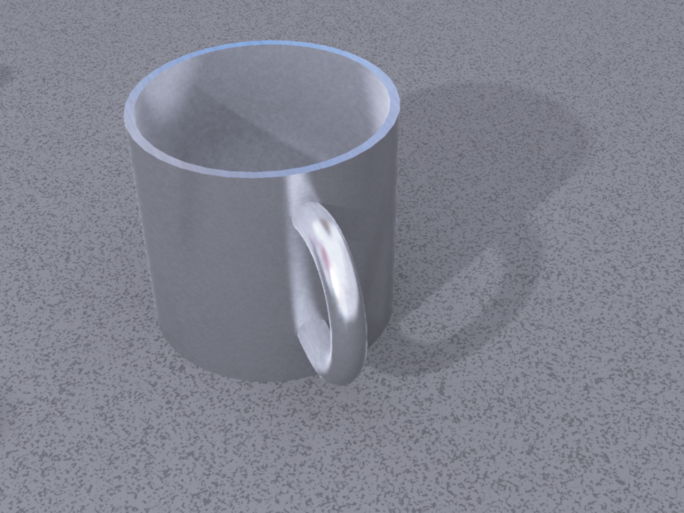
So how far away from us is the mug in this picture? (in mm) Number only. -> 281
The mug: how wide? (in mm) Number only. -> 80
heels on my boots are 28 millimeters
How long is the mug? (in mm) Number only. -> 113
